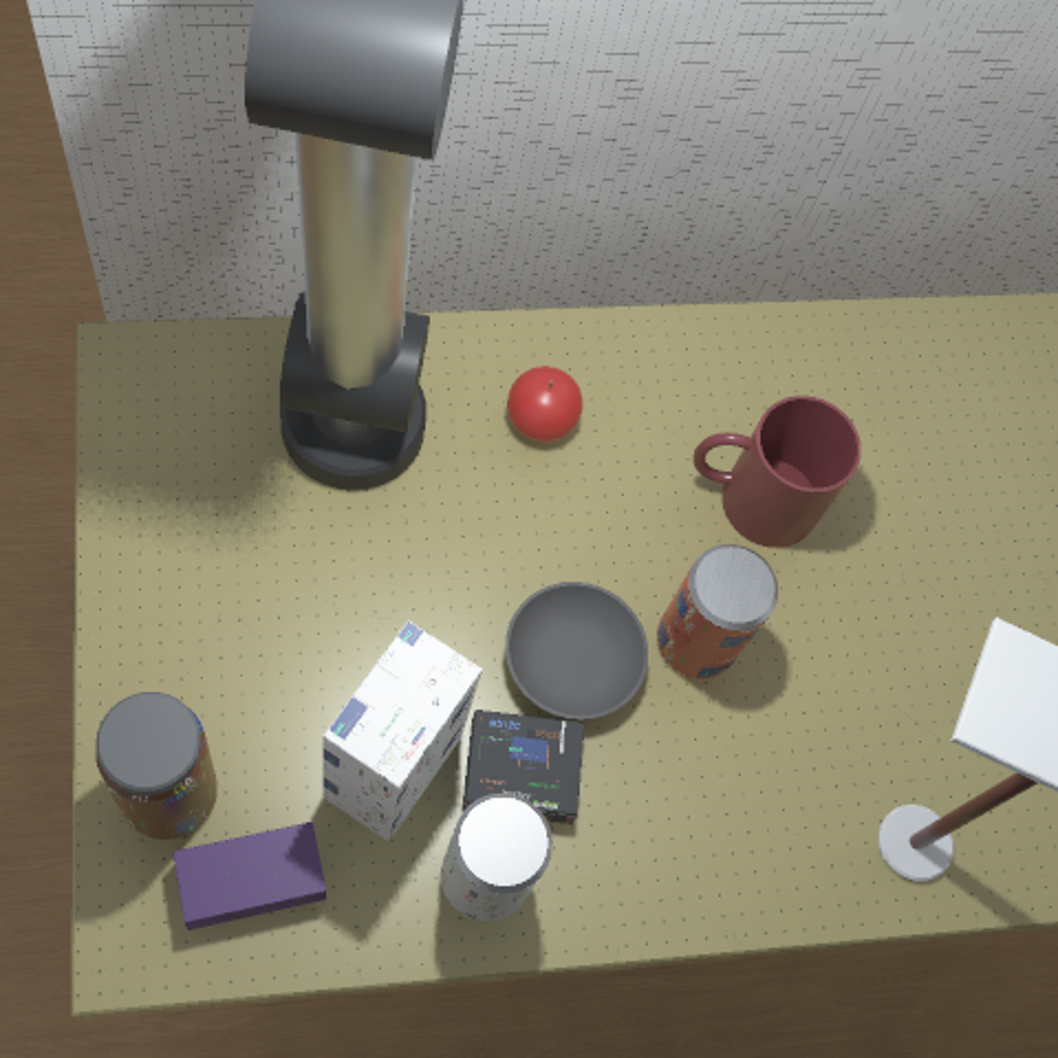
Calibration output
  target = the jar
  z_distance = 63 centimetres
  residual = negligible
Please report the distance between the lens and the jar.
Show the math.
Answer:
Depth ≈ 63.0 cm, as given
There's nothing to calculate: the depth is 63.0 cm.
